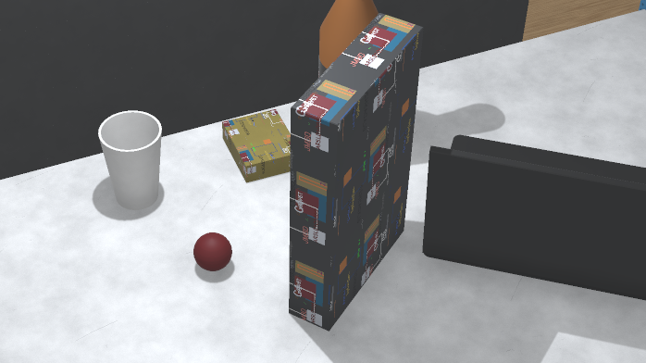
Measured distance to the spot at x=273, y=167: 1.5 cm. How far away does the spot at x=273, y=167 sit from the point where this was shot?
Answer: About 1.49 m, going by the photo. Is 1.5 cm a typo?
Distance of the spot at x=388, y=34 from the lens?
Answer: About 1.23 m from the camera.
